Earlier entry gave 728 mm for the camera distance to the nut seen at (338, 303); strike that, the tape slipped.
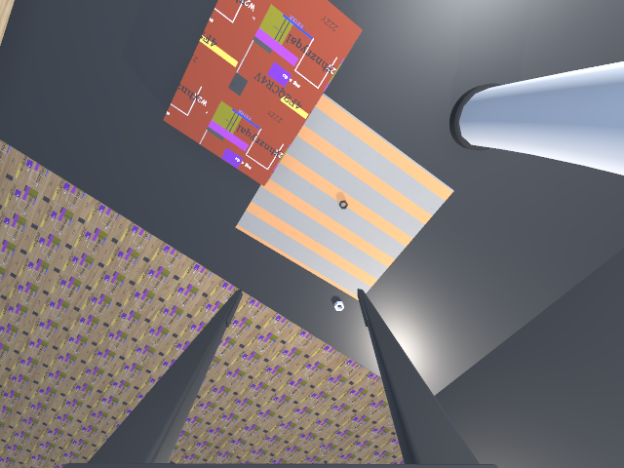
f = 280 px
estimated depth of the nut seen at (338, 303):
535 mm.
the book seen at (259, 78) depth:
384 mm.
